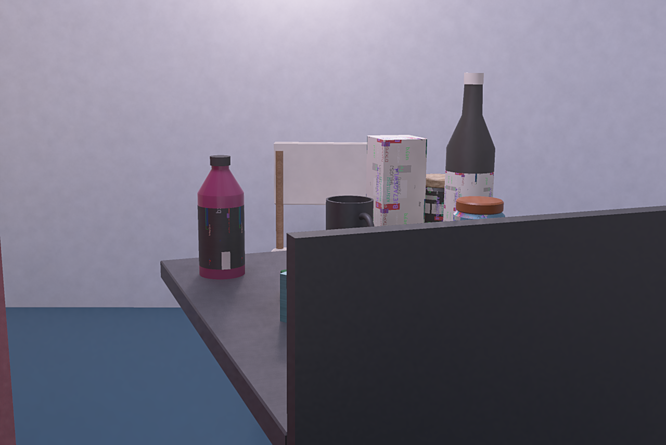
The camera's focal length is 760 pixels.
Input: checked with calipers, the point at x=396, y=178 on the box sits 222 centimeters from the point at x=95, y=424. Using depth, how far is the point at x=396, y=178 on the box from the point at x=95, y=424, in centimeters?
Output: 222 cm
